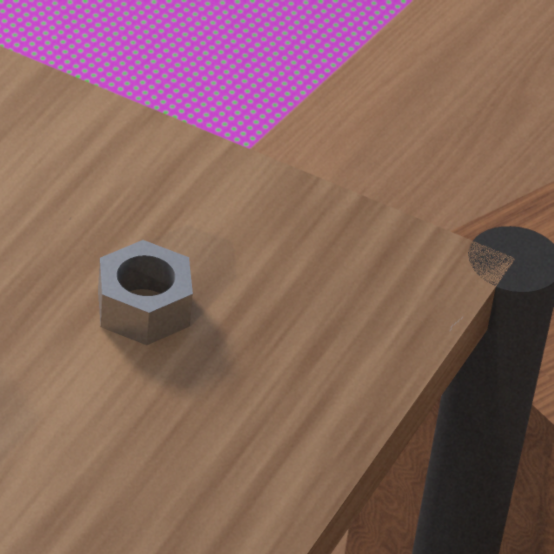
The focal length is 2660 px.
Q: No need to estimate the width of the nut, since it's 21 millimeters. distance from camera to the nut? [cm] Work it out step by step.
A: Actual size = 2.1 cm (given)
Endpoints: (98, 292), (192, 292)
Size in pixels = 192 - 98 = 94 px
Depth = focal length * actual size / size in pixels = 2660 * 2.1 / 94 = 59.4 cm
